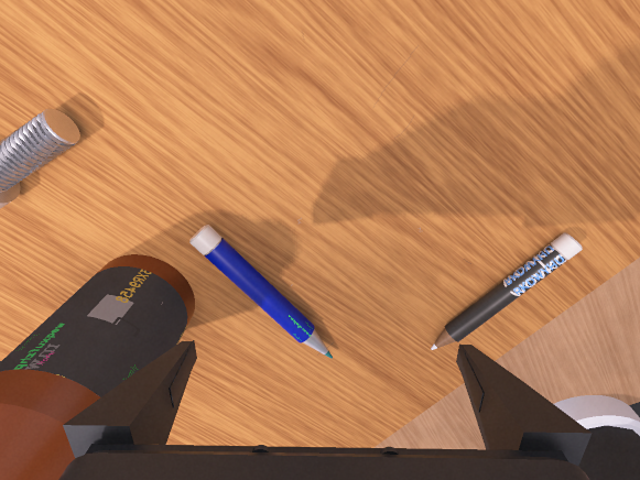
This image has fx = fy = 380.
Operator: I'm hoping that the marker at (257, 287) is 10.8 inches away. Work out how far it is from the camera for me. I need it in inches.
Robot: 9 inches.
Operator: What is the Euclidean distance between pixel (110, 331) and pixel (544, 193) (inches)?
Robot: 9.5 inches.
